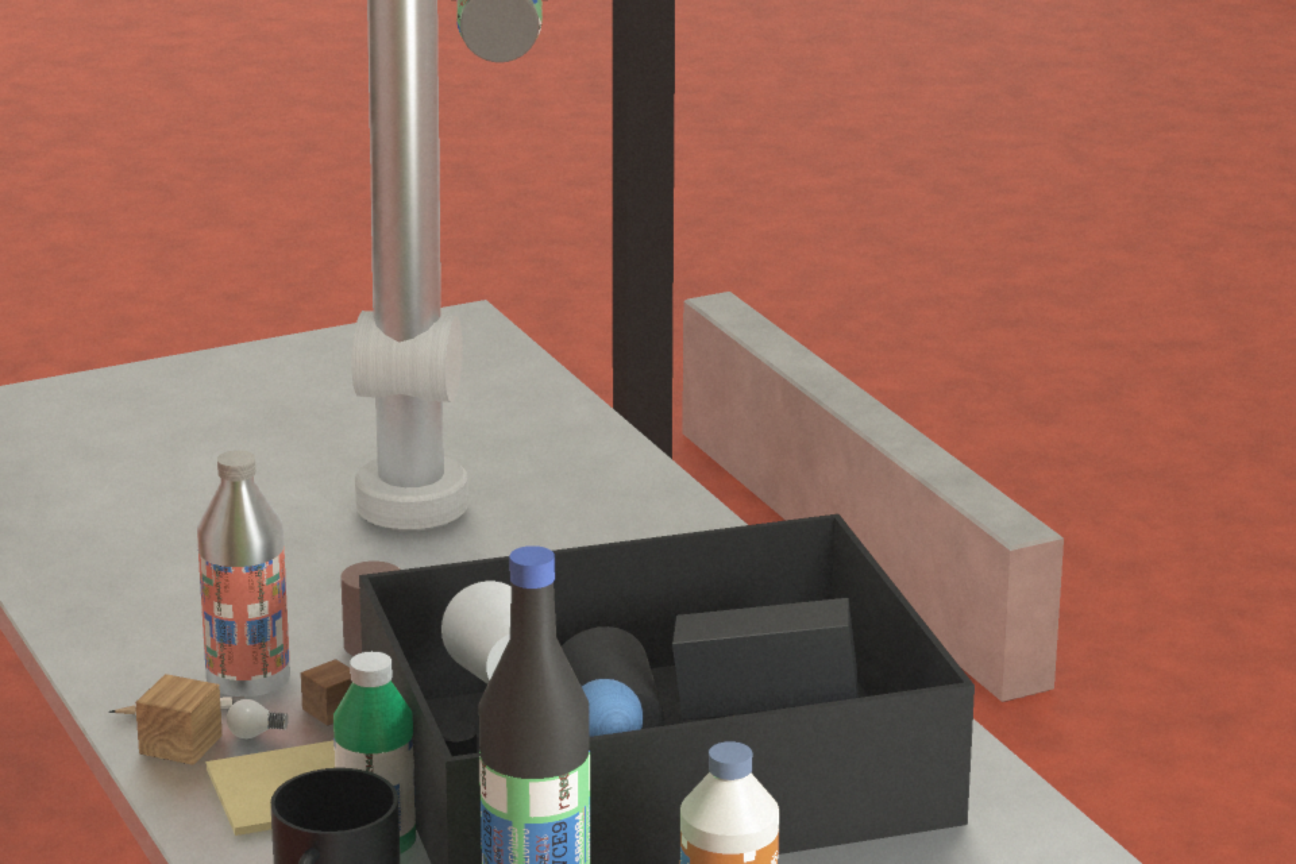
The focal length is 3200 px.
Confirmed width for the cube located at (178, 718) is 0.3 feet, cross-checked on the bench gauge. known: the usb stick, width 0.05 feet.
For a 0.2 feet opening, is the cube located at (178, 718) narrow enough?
no
